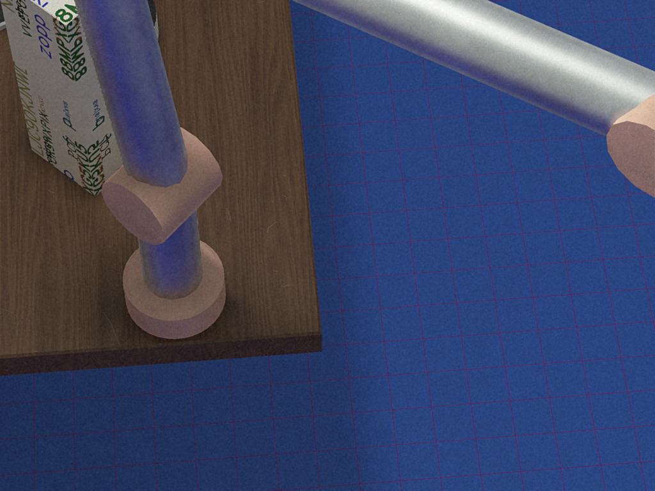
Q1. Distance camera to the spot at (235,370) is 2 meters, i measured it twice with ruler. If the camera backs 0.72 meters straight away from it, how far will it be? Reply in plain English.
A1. That would be 2.72 meters.

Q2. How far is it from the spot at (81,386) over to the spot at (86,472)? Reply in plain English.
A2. The Euclidean distance from the spot at (81,386) to the spot at (86,472) measures 0.09 meters.

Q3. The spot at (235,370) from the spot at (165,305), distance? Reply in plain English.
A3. The Euclidean distance from the spot at (235,370) to the spot at (165,305) measures 0.67 meters.

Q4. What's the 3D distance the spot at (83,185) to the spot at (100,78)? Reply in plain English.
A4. The straight-line distance between the spot at (83,185) and the spot at (100,78) is 0.26 meters.

